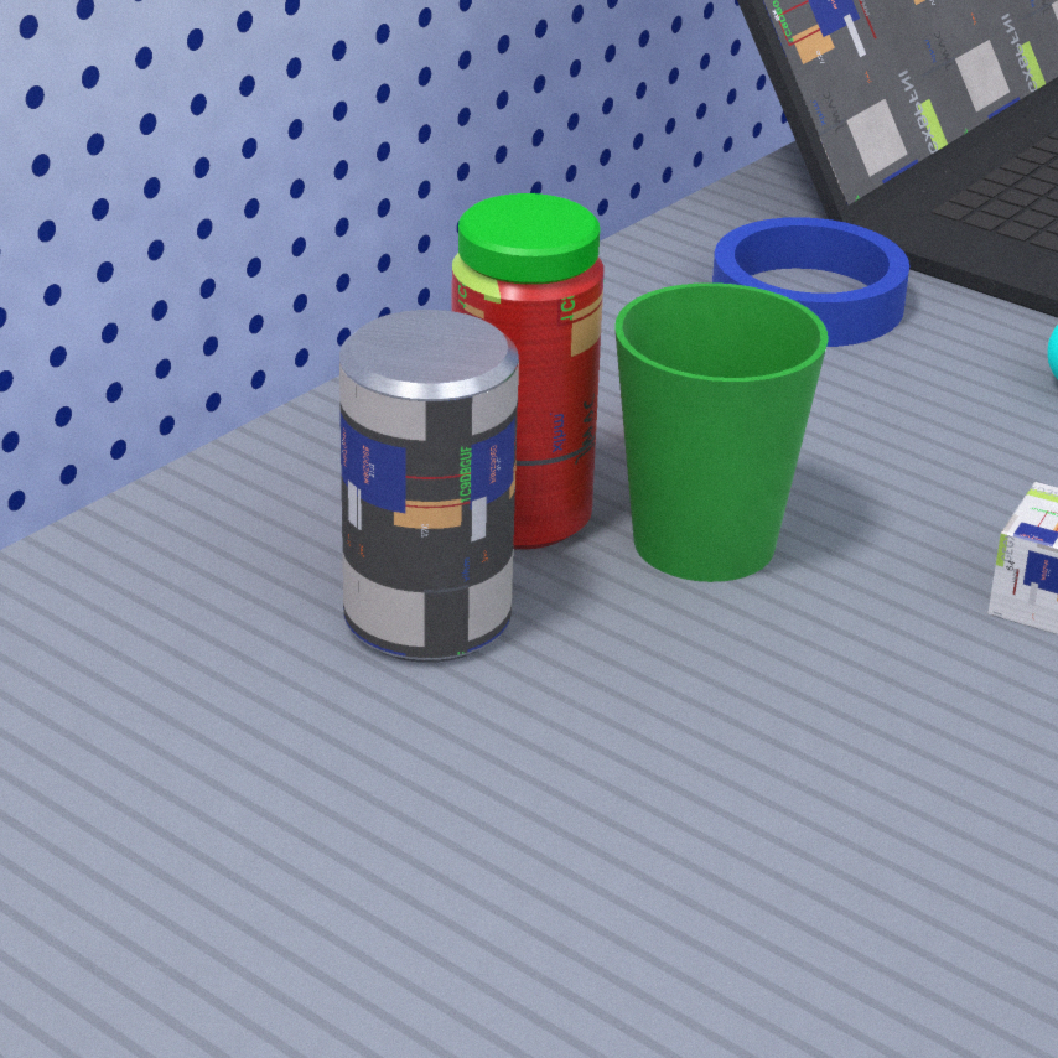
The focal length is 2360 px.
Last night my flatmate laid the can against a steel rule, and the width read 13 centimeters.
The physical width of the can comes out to 13 centimeters.
